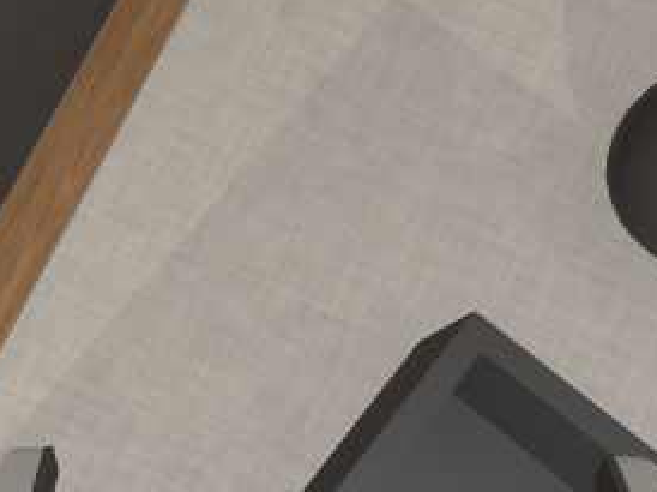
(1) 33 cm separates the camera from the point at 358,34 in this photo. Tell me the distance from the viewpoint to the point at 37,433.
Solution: The depth is 28 cm.
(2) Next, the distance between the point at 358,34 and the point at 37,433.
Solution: Straight line: 20 cm.
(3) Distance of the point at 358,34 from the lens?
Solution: The stated value is 33 cm.
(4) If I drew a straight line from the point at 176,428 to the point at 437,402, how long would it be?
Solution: Straight line: 11 cm.
